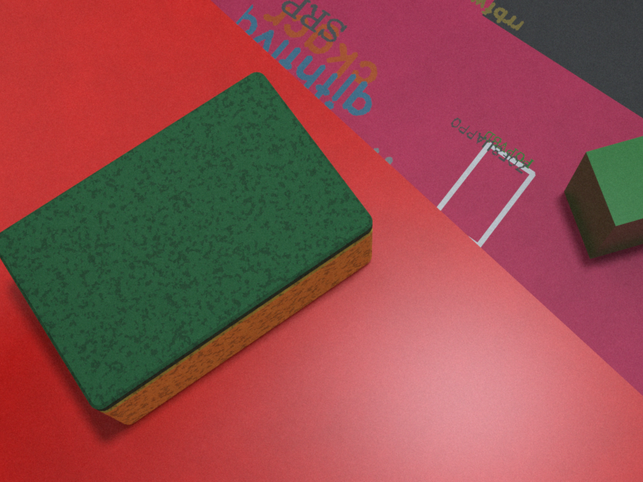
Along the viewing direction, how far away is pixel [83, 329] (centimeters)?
29.7 centimetres
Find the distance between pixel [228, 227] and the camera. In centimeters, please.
30.5 centimetres
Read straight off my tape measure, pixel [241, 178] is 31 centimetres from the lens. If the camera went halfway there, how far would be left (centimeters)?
15.5 centimetres
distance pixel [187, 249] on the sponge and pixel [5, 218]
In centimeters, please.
8.9 centimetres
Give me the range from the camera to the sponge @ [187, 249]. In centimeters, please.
30.3 centimetres
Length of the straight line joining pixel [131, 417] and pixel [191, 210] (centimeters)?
7.2 centimetres
